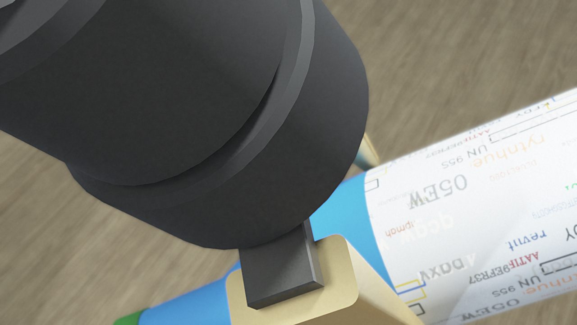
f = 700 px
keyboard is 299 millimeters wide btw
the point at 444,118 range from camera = 2029 millimeters
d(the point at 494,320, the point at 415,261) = 1400 millimeters
